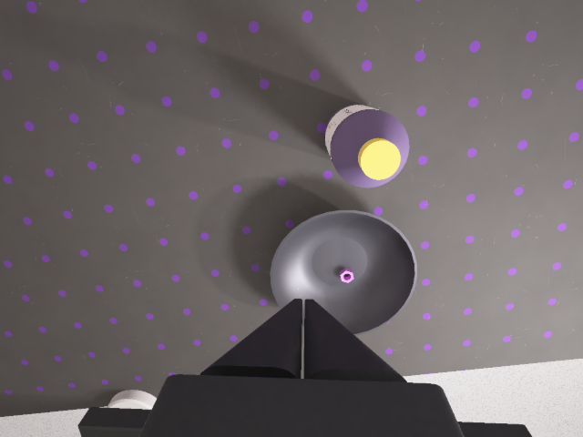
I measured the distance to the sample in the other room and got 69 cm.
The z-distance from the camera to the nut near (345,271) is 44 cm.
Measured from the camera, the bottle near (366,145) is 26 cm away.
